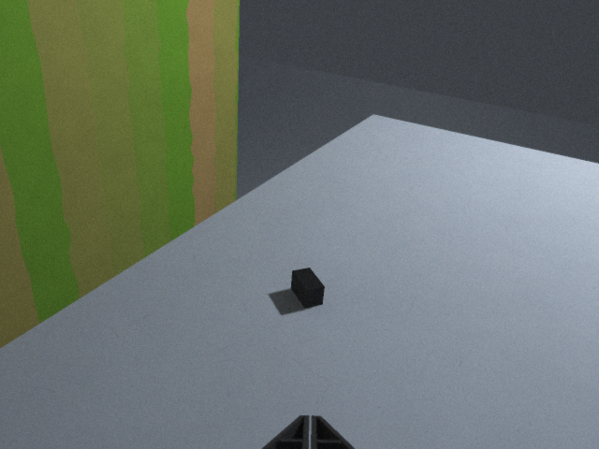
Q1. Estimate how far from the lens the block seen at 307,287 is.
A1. 45.9 cm from the camera.

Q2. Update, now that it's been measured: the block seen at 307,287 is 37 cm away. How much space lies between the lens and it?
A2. No need to estimate: it's 37 cm.

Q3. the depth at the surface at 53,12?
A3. The camera is 58.9 cm from the surface at 53,12.

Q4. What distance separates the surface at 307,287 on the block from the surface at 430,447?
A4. It comes to 13.8 cm.

